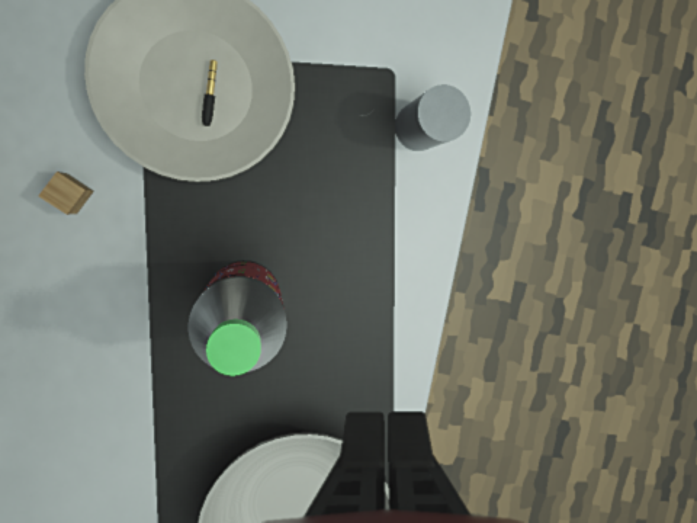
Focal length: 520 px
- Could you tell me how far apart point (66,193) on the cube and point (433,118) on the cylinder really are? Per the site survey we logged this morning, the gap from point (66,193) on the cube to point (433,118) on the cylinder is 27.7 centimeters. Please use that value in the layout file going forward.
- 27.7 centimeters
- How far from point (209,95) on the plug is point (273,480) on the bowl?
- 32.9 centimeters
